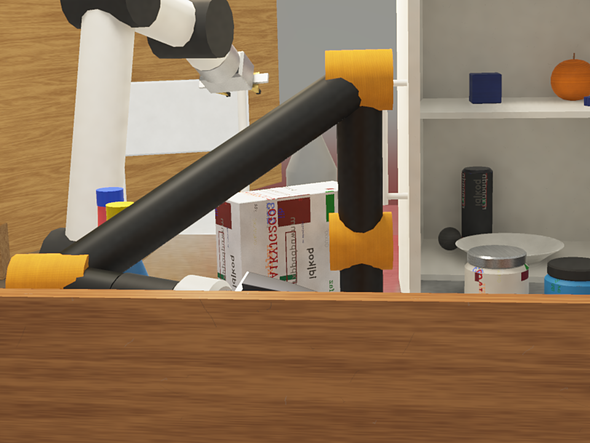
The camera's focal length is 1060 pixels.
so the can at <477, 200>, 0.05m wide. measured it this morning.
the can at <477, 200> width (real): 0.05m
